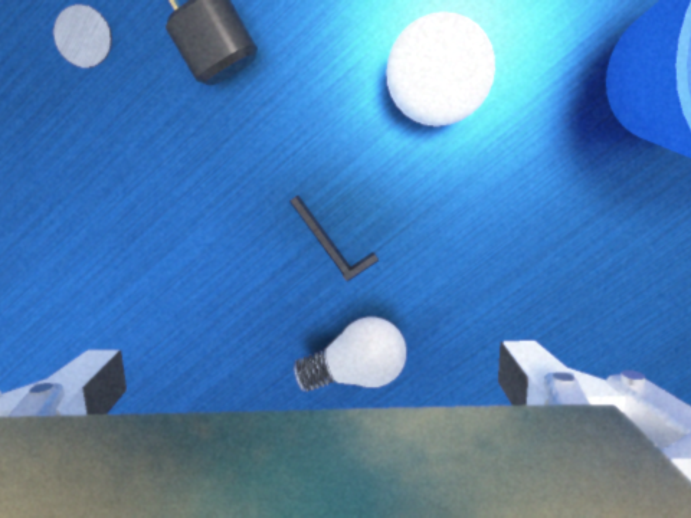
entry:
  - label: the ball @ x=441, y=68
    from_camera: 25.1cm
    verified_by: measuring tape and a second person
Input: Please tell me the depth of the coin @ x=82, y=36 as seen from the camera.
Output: 31cm
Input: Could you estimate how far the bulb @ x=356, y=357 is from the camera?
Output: 30.9cm
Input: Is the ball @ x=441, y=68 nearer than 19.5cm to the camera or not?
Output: no
